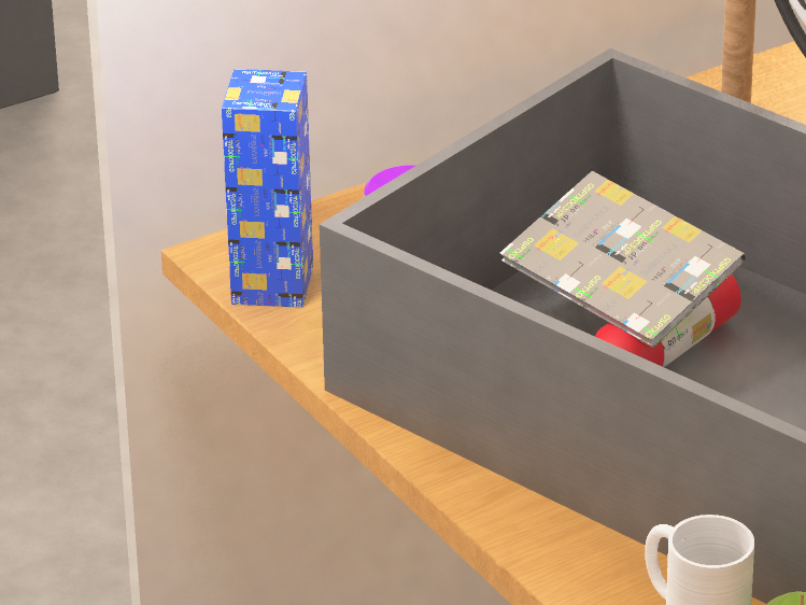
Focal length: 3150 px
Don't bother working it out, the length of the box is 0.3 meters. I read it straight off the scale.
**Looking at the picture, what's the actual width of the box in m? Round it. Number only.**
0.1

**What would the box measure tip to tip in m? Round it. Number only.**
0.3

